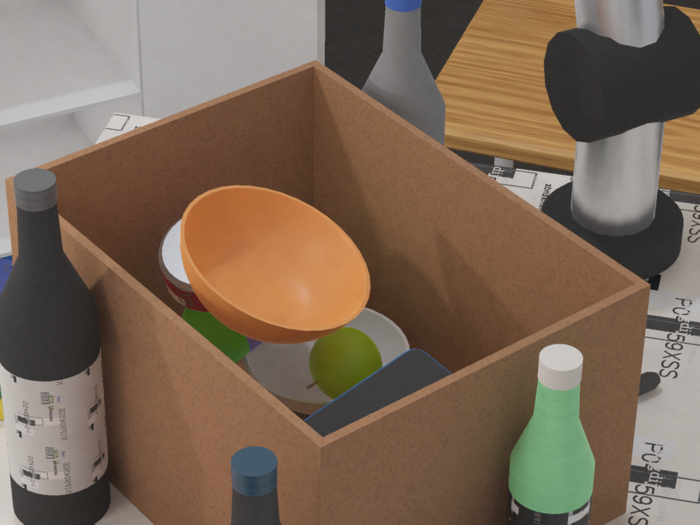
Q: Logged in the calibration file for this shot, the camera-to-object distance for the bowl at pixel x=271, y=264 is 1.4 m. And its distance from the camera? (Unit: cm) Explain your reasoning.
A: Distance from the camera = 140.0 cm (your figure)
Answer: 140.0 cm
